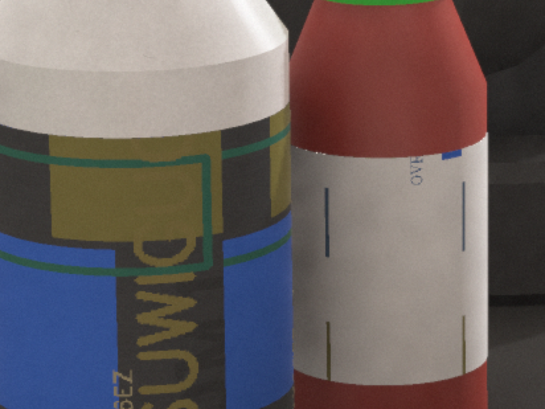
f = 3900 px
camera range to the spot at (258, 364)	0.782 m
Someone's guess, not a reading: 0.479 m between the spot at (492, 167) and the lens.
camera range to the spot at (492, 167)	0.914 m
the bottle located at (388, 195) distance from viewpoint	0.805 m
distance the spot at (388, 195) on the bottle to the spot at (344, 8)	0.04 m
